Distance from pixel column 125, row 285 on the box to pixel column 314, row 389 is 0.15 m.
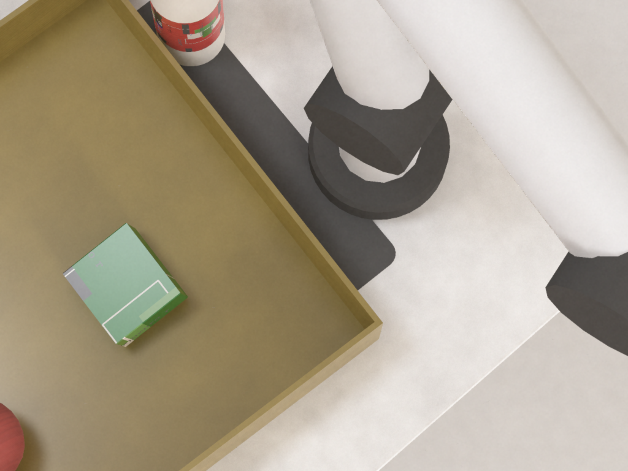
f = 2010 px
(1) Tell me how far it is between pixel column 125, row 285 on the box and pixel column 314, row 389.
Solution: 0.15 m
